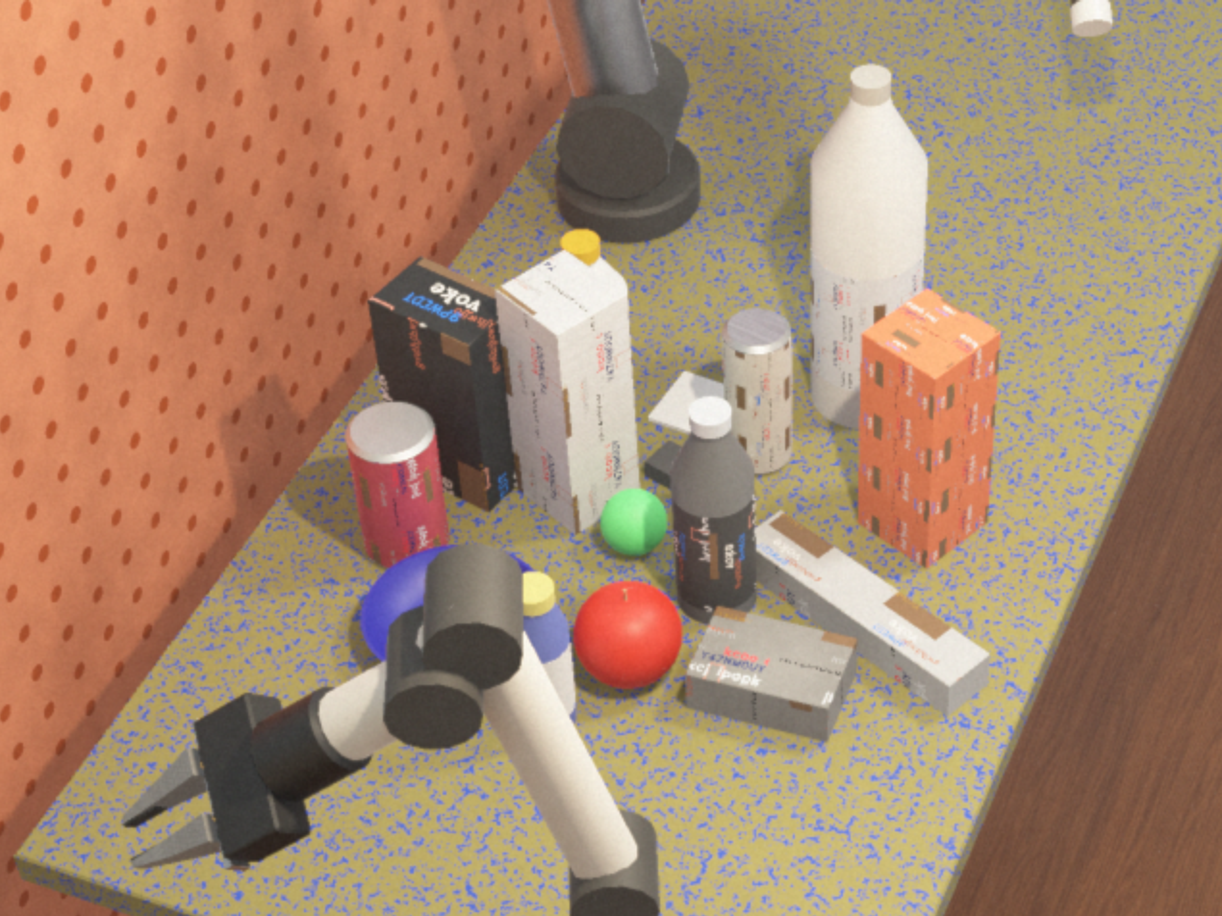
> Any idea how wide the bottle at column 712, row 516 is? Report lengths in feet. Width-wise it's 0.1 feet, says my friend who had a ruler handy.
0.1 feet.
